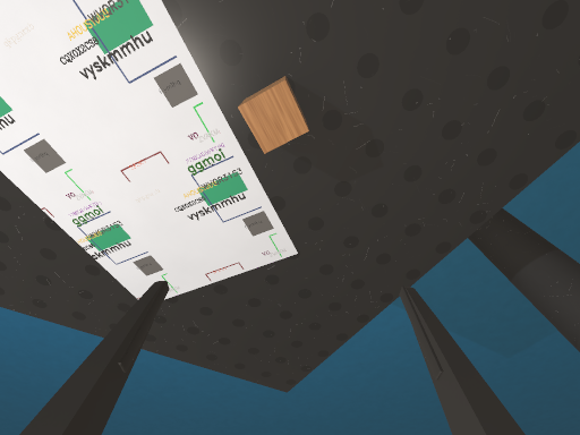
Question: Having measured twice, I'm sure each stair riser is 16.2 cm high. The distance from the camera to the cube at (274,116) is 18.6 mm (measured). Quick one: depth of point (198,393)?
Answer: ~204.3 cm

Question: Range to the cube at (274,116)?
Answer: I think there's been a mix-up: it looks like 18.6 cm, not 18.6 mm.

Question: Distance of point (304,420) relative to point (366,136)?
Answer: ~275 cm

